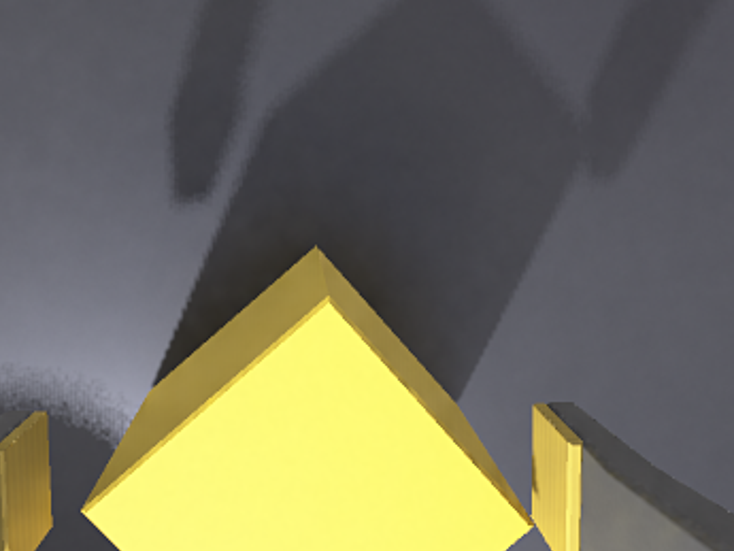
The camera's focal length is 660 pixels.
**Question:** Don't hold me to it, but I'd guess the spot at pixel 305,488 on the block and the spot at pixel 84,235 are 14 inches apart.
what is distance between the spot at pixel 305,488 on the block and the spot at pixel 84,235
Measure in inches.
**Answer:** 3.3 inches

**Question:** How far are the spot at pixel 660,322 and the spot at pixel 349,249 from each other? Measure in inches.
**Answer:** 3.3 inches

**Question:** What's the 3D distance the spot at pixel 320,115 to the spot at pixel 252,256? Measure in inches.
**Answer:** 1.5 inches

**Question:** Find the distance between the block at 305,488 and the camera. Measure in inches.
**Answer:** 4.5 inches

